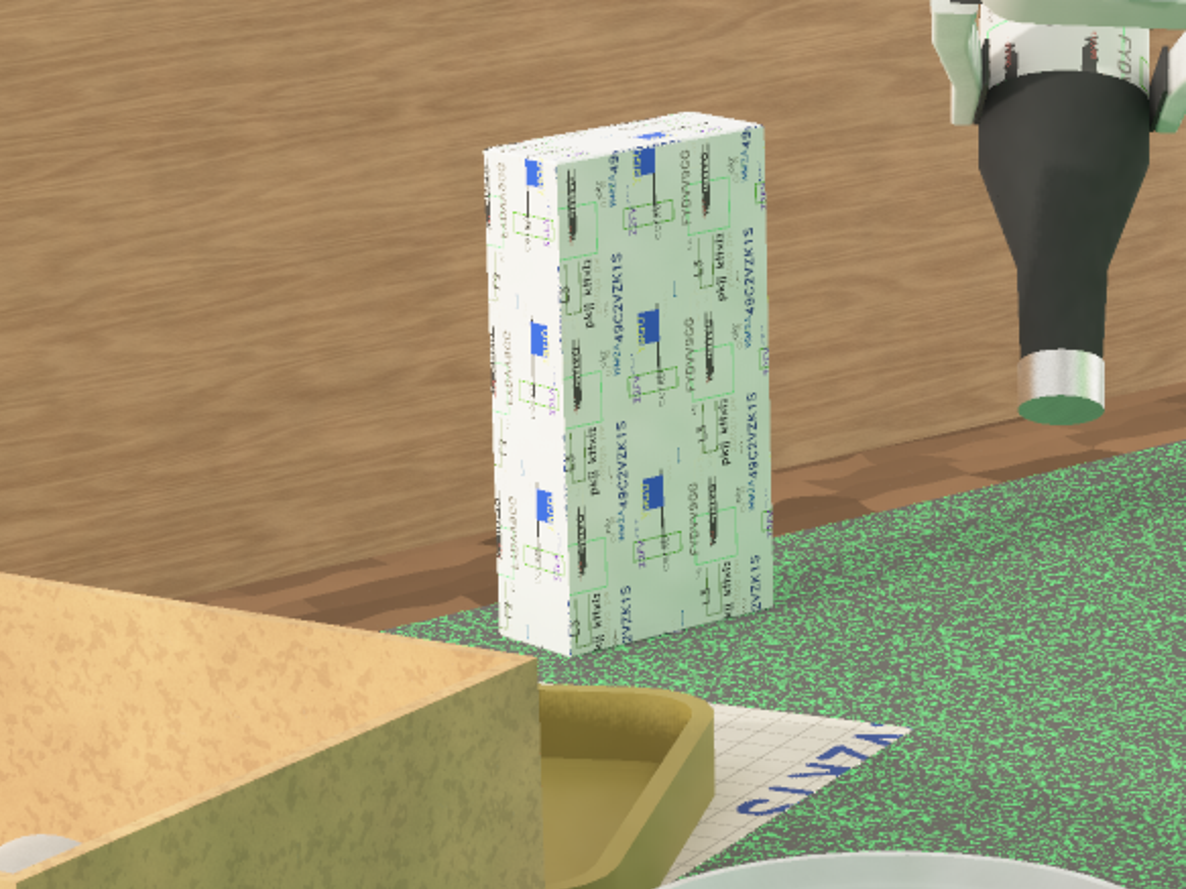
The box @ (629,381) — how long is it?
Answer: About 0.17 m
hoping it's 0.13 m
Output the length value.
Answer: About 0.17 m
